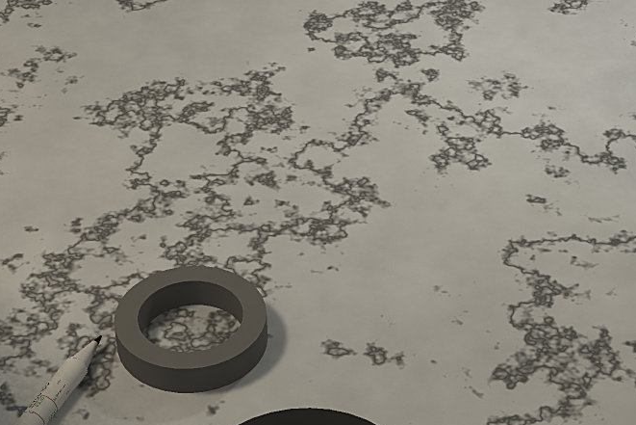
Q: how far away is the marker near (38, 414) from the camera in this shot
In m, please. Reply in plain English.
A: It's 1.2 m away.
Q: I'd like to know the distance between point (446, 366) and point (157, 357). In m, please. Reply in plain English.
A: 0.21 m or so.
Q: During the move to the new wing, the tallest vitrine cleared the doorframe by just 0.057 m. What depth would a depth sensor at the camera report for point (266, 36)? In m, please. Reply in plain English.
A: Roughly 1.59 m from the viewpoint.
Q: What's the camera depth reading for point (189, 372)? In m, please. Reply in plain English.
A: Around 1.23 m.
